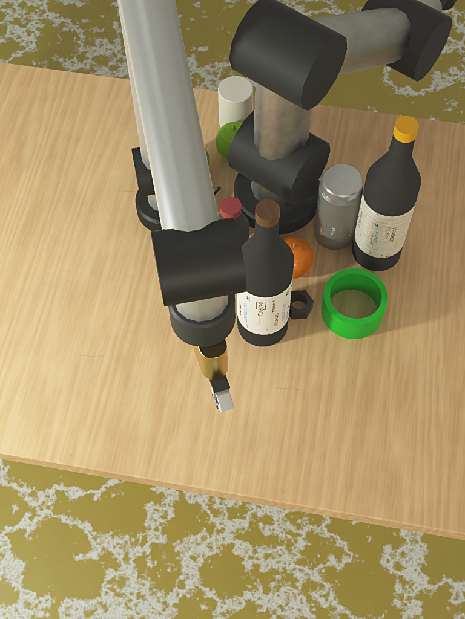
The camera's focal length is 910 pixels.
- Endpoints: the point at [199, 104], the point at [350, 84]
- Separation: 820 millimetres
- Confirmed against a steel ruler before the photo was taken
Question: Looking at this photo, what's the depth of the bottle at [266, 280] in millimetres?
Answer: 1039 millimetres

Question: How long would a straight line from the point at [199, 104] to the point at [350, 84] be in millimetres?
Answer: 820 millimetres

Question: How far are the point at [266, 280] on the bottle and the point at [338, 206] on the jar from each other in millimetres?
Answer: 183 millimetres

